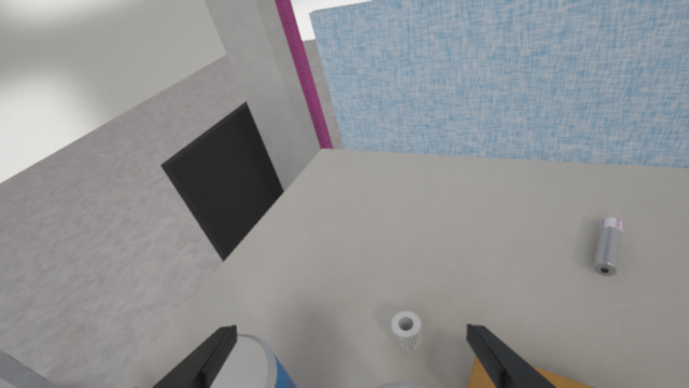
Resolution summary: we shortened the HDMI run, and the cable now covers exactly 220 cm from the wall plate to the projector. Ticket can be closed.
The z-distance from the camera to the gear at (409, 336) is 30.8 cm.
